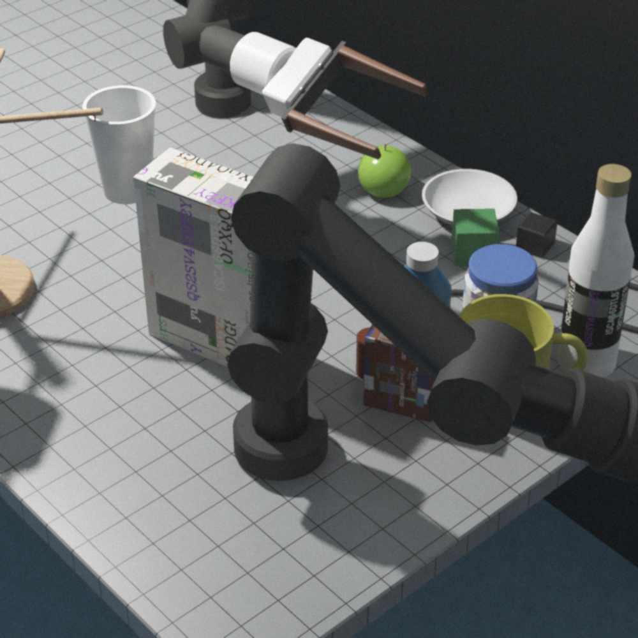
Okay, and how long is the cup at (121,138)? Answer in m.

approx. 0.12 metres

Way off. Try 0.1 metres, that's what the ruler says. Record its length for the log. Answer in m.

0.1 metres

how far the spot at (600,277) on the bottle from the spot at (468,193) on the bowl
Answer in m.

approx. 0.3 metres

